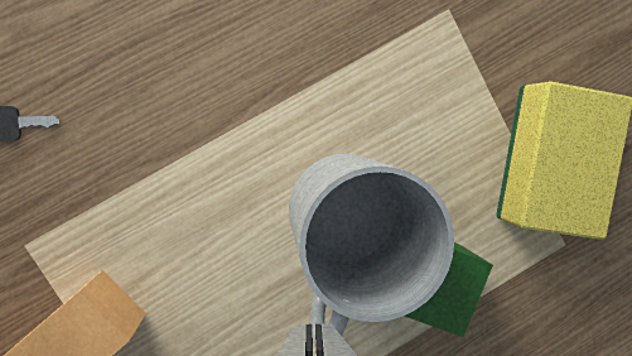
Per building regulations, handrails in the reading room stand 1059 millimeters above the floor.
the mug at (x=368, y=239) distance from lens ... 351 millimeters.
